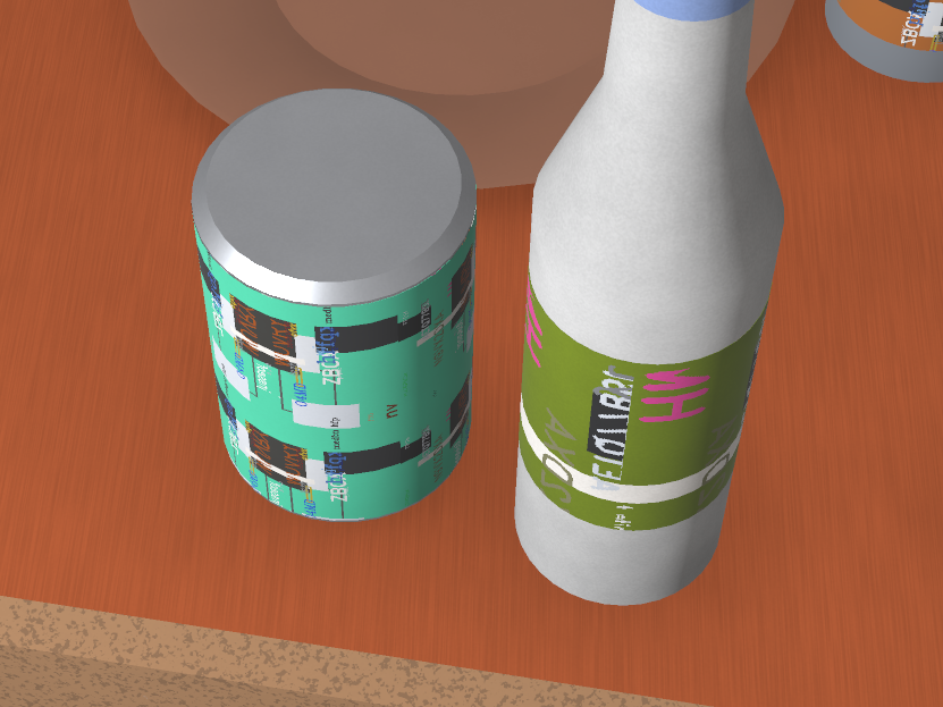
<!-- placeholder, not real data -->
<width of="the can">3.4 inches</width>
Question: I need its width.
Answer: 2.8 inches

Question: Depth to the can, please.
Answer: 21 inches

